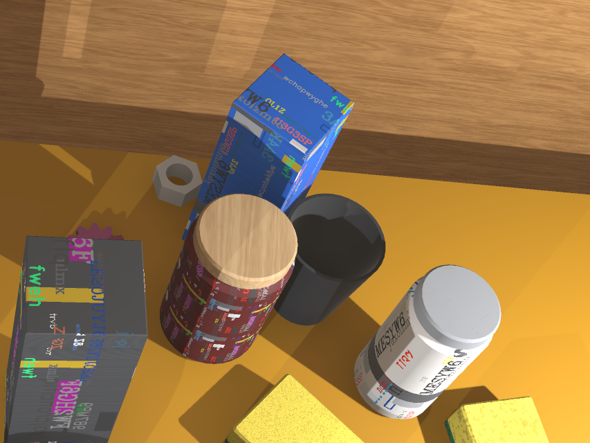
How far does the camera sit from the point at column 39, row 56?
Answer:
105.3 cm
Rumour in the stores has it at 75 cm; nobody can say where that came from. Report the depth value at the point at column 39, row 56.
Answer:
105.3 cm
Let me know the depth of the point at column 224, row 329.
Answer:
78.4 cm
